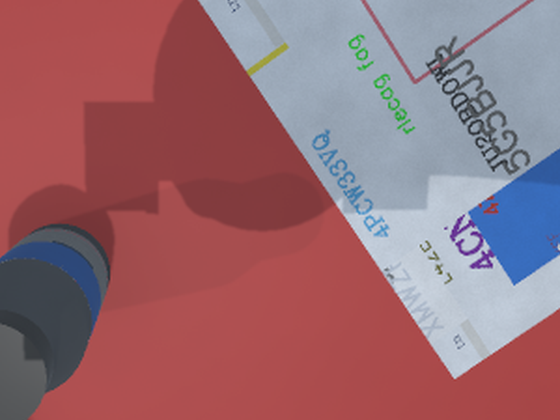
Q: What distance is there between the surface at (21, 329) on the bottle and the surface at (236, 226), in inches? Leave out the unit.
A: 5.9
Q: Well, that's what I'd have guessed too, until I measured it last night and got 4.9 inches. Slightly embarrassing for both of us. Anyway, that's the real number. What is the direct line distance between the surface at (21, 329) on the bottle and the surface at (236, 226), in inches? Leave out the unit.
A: 4.9
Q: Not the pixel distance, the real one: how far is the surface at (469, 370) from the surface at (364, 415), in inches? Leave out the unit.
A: 1.7
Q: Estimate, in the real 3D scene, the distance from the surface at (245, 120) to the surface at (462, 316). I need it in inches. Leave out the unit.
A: 4.3
